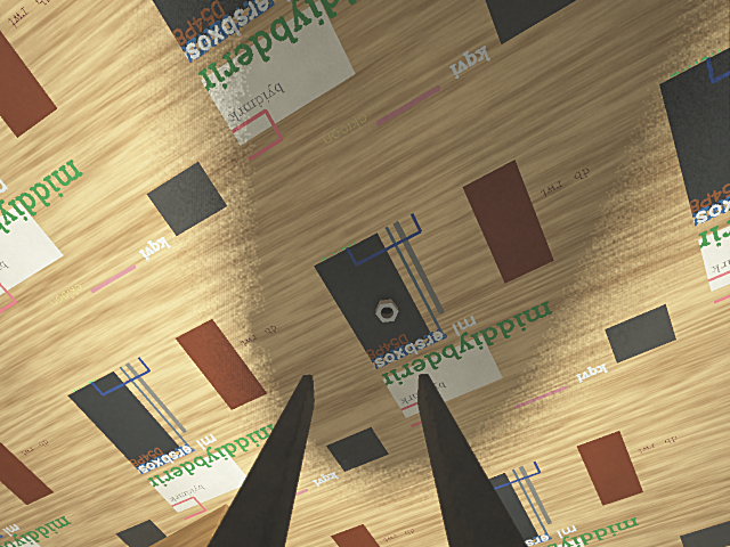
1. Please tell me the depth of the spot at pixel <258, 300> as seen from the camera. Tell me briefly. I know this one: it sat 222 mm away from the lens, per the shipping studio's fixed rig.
222 mm.
